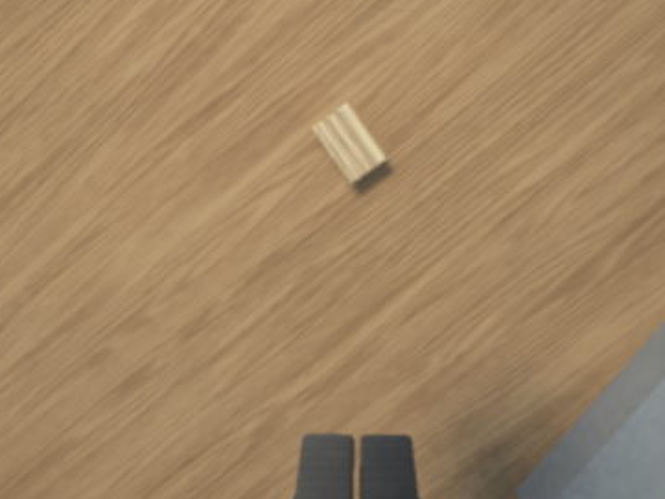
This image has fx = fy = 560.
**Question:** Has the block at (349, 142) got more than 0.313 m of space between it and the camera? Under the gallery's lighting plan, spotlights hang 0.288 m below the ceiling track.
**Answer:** No.

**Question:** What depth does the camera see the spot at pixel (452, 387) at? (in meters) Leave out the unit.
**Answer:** 0.301

